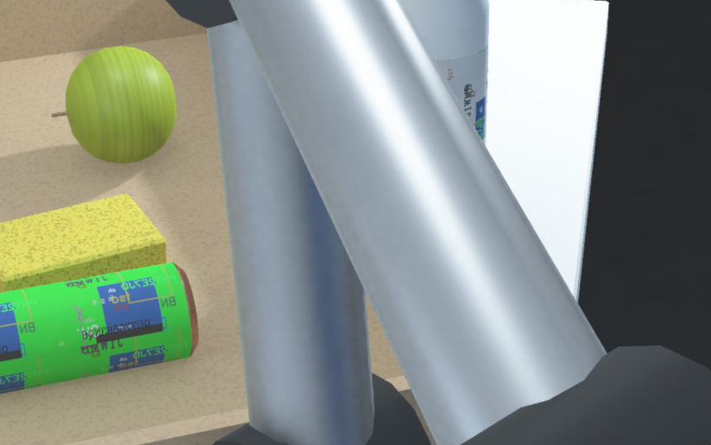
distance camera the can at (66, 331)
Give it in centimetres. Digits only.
103.2
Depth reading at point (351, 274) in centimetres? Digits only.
78.4
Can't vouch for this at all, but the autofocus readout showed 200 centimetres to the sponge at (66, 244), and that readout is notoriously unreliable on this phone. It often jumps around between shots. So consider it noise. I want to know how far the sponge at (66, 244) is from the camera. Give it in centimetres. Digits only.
113.3
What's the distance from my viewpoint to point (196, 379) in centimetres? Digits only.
106.3
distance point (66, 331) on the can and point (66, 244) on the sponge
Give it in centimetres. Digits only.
11.1
